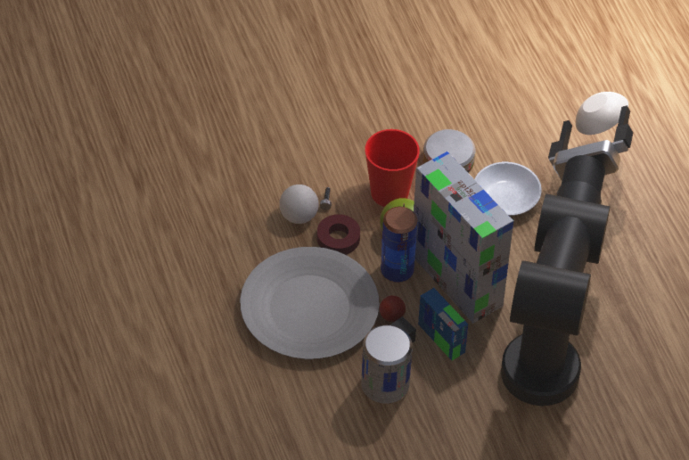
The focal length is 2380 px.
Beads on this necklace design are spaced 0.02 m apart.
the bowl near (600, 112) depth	3.82 m
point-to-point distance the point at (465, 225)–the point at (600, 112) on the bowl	0.38 m
